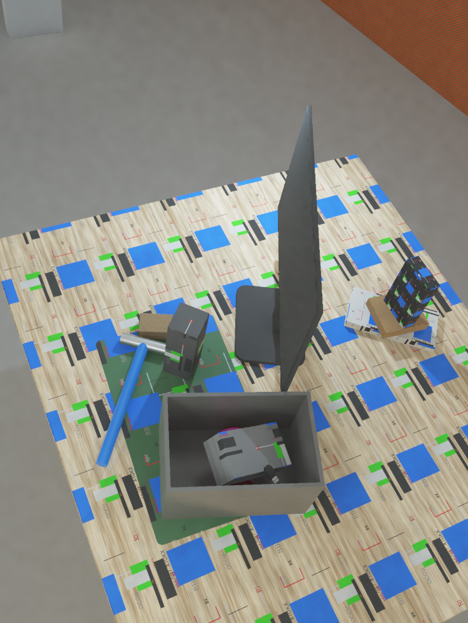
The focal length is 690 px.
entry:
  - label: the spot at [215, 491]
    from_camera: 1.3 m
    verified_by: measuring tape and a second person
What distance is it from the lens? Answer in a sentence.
The camera sees the spot at [215, 491] at a depth of 1.3 m.
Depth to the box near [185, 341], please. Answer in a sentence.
The z-distance from the camera to the box near [185, 341] is 1.47 m.
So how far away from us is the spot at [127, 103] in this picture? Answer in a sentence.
The camera is separated from the spot at [127, 103] by 3.42 m.
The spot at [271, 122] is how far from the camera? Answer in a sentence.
The range from the camera to the spot at [271, 122] is 3.49 m.
